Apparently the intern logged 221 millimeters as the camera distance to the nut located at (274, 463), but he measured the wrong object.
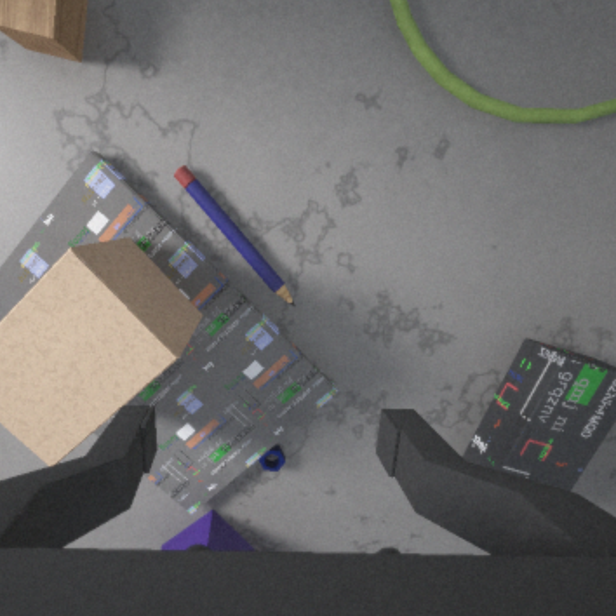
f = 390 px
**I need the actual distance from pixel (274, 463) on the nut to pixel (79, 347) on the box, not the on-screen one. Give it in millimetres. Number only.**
163

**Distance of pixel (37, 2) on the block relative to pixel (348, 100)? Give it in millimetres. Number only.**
156

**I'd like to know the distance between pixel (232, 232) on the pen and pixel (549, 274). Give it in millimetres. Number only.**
187

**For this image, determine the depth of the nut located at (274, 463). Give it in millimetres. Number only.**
263

